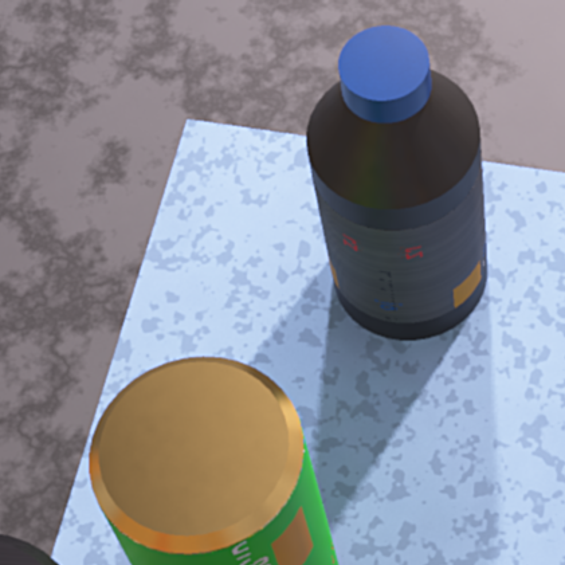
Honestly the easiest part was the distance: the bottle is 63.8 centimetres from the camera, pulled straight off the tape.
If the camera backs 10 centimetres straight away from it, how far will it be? 73.8 centimetres
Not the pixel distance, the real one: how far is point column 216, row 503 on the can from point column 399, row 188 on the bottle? 13.3 centimetres
